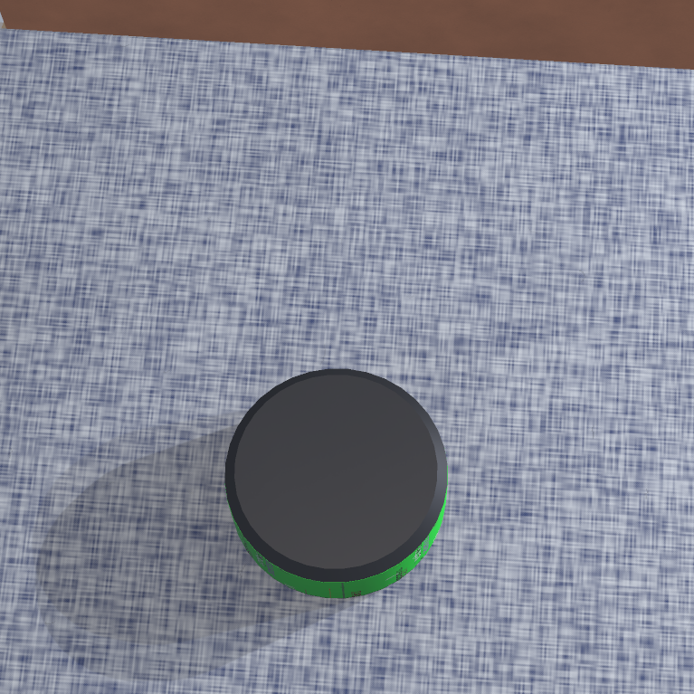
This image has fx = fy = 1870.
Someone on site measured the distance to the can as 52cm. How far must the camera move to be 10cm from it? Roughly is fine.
42cm
